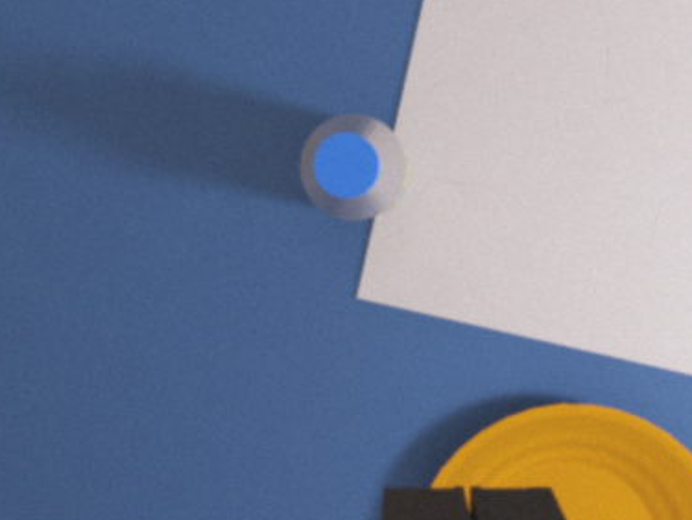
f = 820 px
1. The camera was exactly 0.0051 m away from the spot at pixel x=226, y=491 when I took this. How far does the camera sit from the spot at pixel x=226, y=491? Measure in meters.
I think there's been a mix-up: it looks like 0.515 m, not 0.0051 m.
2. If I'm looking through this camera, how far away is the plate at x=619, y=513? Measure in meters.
approximately 0.487 m
